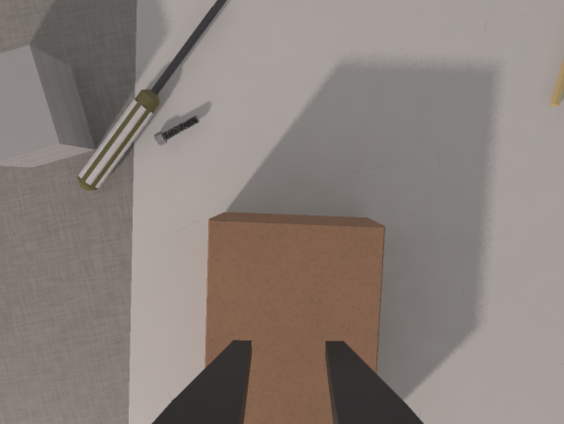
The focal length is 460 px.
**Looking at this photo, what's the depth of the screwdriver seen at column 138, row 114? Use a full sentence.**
The z-distance from the camera to the screwdriver seen at column 138, row 114 is 0.266 m.

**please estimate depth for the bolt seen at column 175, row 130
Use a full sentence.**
Seen from the camera, the bolt seen at column 175, row 130 lies at a depth of 0.275 m.

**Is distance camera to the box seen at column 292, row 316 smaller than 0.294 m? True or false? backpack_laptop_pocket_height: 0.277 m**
true

